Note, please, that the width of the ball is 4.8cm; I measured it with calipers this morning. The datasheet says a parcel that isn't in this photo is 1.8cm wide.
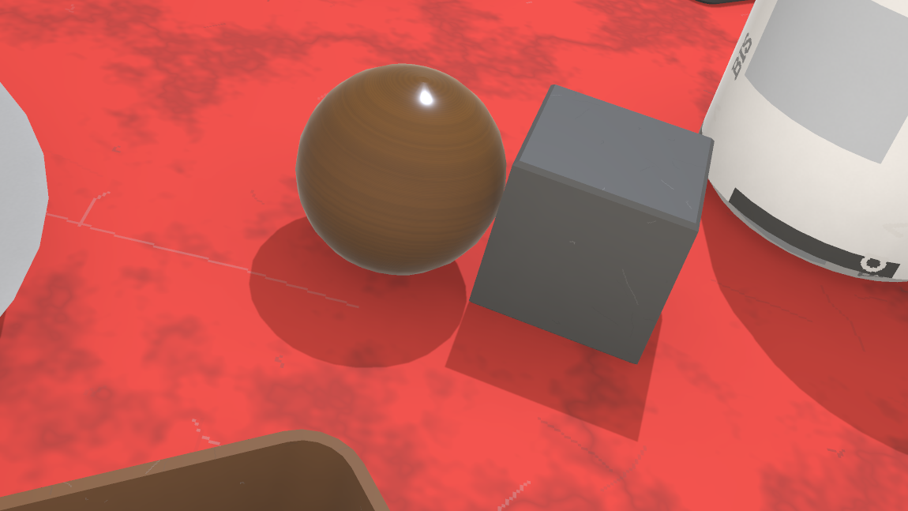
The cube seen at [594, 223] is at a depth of 24.2cm.
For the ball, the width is 4.8cm.
